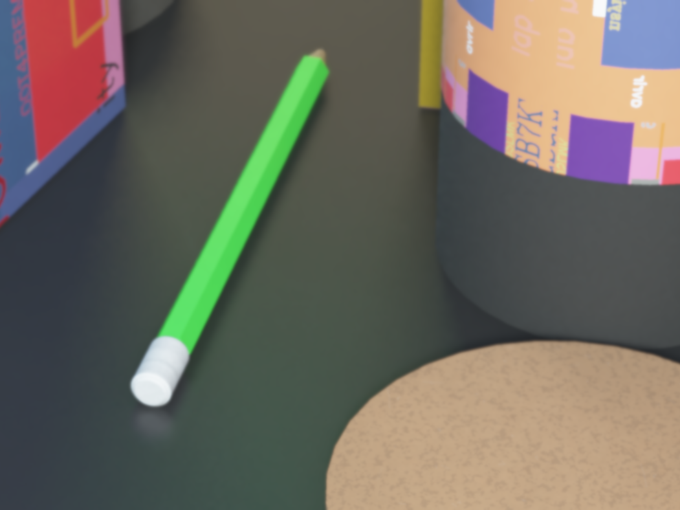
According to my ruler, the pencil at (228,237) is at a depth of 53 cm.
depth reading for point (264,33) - 64 cm
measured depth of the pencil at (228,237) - 53 cm
